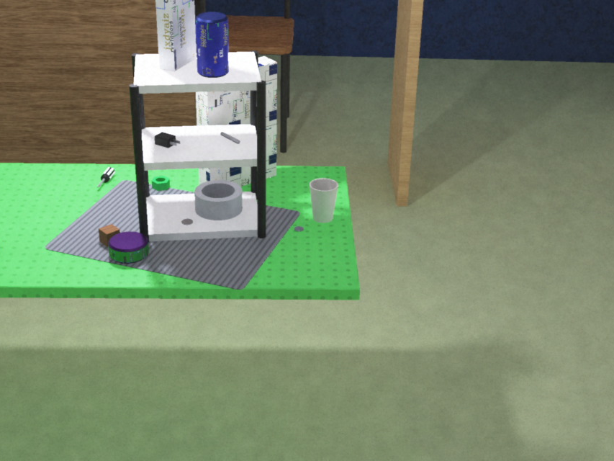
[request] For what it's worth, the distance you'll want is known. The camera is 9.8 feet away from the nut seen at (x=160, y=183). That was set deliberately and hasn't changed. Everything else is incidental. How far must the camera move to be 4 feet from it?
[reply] 5.8 feet
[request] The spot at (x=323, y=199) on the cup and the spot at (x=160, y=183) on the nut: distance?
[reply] 1.7 feet
